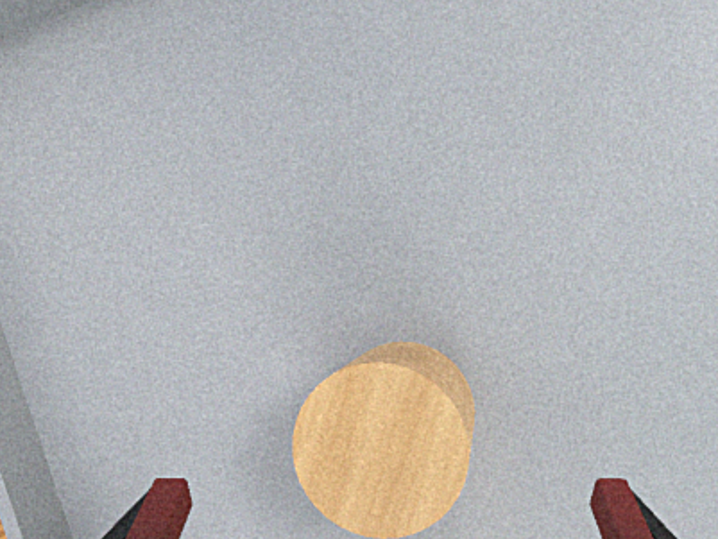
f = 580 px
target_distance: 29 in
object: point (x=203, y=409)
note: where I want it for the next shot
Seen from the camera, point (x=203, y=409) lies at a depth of 7 in.
